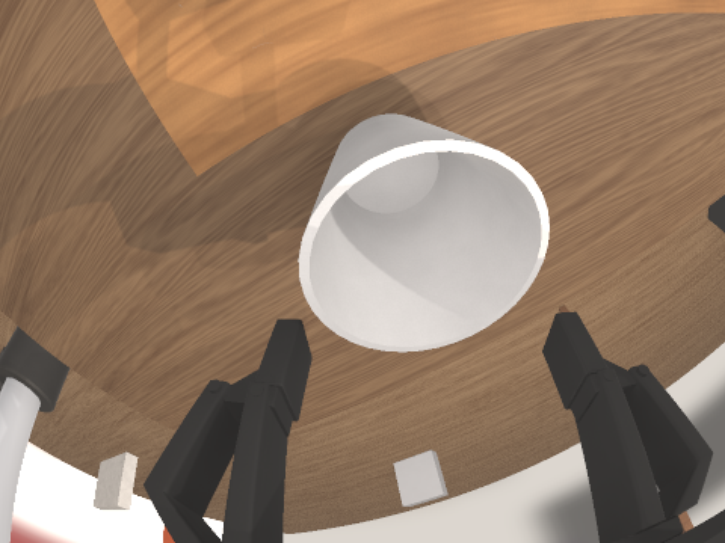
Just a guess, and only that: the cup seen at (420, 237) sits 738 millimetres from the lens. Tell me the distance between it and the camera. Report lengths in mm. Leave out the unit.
160

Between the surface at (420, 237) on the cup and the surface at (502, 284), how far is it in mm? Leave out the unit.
53

